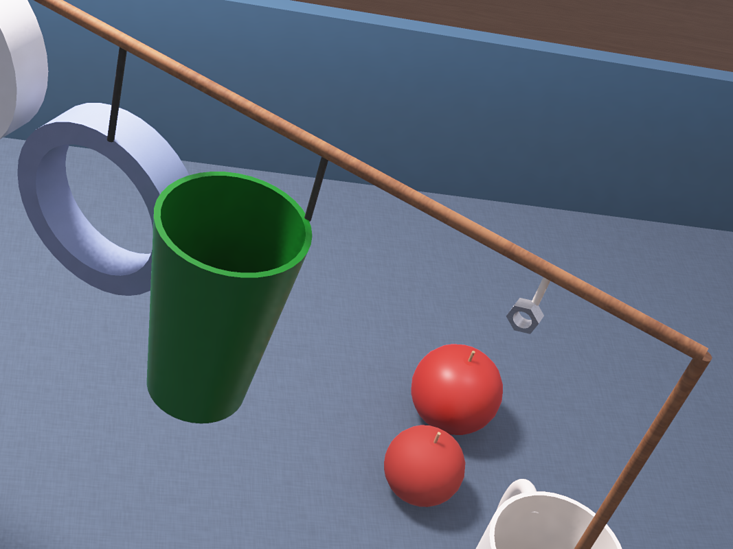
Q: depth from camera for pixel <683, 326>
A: ~1.152 m
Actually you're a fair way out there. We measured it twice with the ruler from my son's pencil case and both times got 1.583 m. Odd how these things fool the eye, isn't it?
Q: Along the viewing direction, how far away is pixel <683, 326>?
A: 1.583 m
